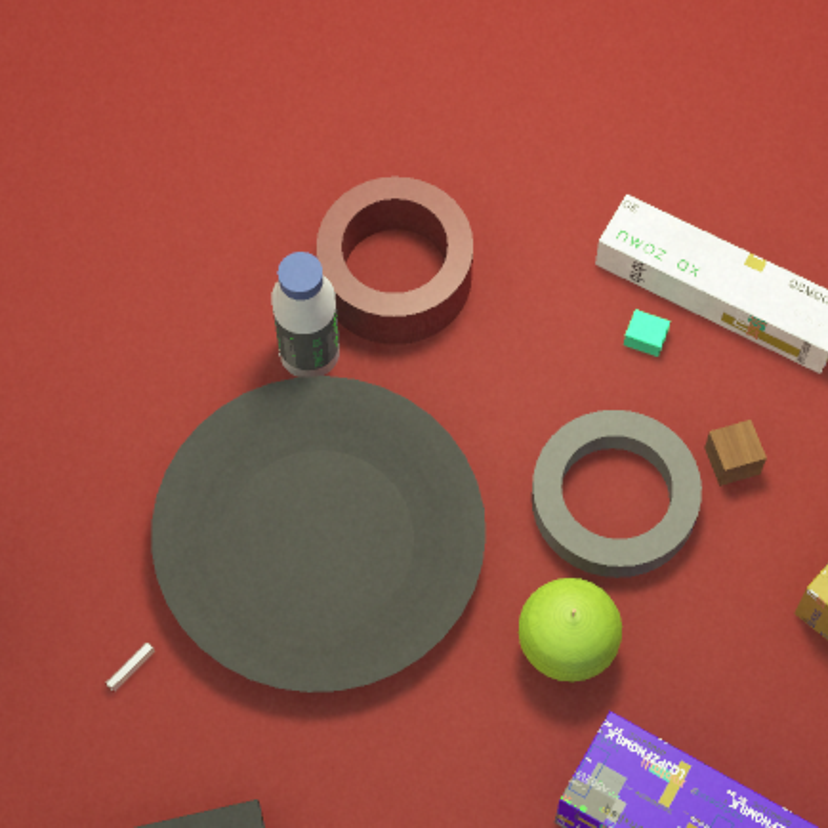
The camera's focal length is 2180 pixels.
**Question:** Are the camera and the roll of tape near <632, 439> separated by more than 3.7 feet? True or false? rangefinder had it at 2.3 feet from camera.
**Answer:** False

